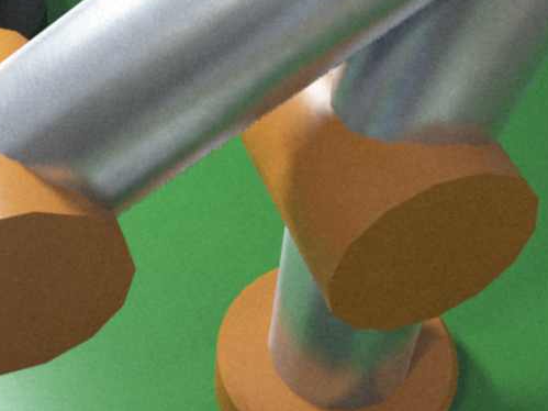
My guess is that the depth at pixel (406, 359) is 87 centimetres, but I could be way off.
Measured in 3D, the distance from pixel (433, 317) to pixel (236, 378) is 12.5 centimetres.
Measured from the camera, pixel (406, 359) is 59.5 centimetres away.
